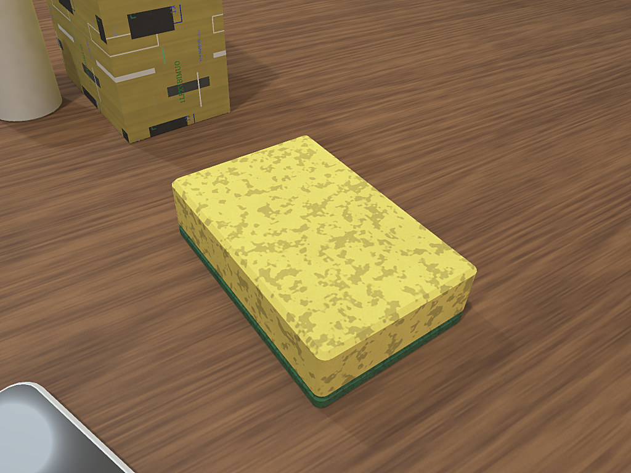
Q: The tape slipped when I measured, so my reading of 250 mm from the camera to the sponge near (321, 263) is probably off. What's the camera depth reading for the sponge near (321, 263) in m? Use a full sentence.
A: Relative to the camera, the sponge near (321, 263) sits at a depth of 0.195 meters.
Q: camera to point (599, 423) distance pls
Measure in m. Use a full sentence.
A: Point (599, 423) has a depth from the camera of 0.186 meters.
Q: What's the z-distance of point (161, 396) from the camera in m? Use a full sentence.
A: Measured from the camera, point (161, 396) is 0.187 meters away.
